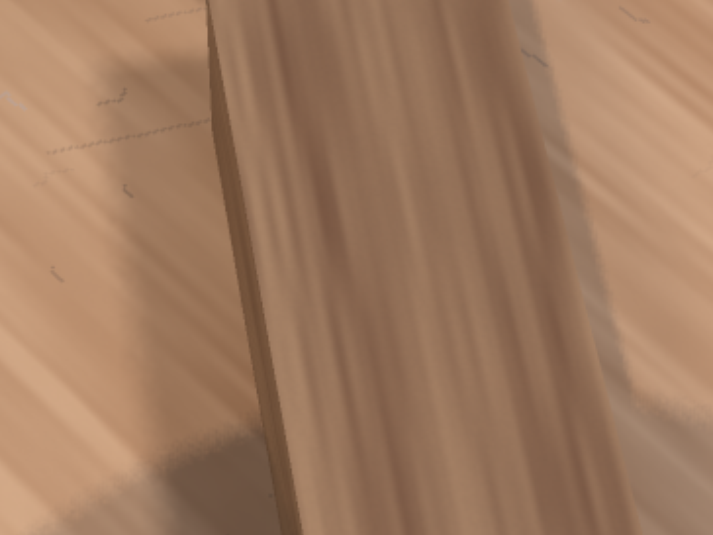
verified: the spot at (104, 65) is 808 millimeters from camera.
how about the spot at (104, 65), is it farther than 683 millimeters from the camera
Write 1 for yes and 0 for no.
1
